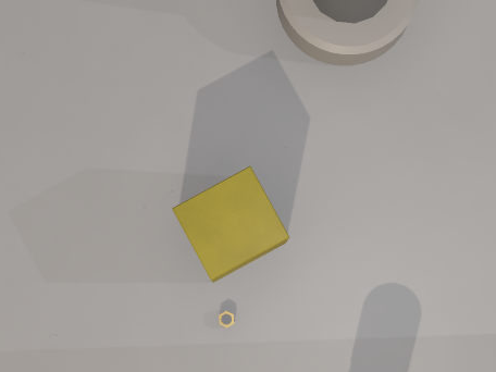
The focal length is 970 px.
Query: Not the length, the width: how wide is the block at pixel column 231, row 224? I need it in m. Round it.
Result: Edge to edge, the block at pixel column 231, row 224 spans 0.05 metres.
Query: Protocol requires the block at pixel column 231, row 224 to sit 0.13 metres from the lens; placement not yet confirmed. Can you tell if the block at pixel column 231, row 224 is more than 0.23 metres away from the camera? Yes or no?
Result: Yes.
